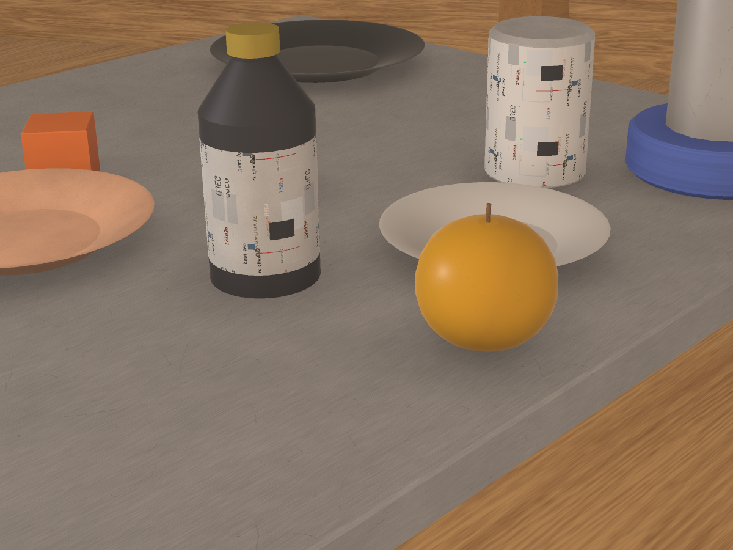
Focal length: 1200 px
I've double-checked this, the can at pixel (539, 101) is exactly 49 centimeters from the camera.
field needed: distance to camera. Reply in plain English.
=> Seen from the camera, the can at pixel (539, 101) lies at a depth of 49 centimeters.
